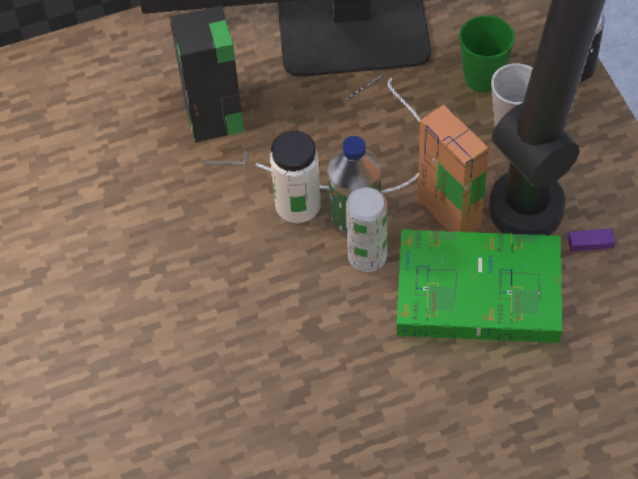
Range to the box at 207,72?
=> The camera depth at the box at 207,72 is 210 centimetres.
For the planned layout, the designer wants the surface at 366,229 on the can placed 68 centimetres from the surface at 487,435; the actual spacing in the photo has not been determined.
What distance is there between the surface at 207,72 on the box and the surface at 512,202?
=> The vector from the surface at 207,72 on the box to the surface at 512,202 has a length of 45 centimetres.
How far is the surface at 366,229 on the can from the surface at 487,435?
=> Taking depth into account, the surface at 366,229 on the can and the surface at 487,435 are 31 centimetres apart.
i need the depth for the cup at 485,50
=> The cup at 485,50 has a depth from the camera of 226 centimetres.
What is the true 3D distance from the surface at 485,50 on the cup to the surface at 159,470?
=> The direct distance between the surface at 485,50 on the cup and the surface at 159,470 works out to 78 centimetres.
